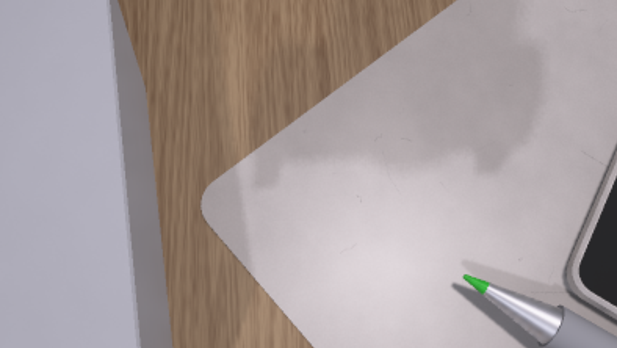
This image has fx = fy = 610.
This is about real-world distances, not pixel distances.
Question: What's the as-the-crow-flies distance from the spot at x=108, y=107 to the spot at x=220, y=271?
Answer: About 89 mm.

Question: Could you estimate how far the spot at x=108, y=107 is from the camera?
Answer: Around 172 mm.

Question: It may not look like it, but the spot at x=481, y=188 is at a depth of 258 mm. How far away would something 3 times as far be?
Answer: That comes to 774 mm.

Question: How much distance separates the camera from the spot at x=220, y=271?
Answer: That's 236 mm.

